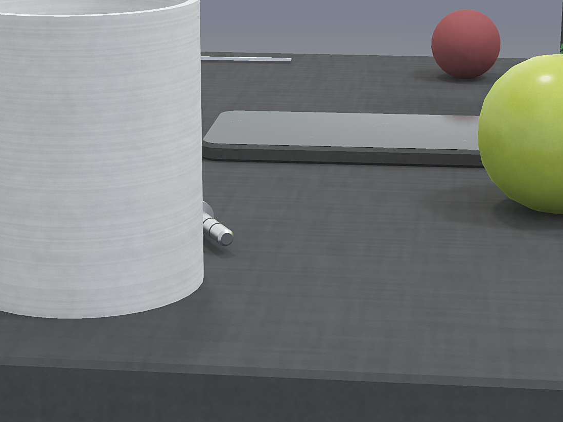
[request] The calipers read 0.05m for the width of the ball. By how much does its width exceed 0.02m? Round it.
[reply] 0.03m
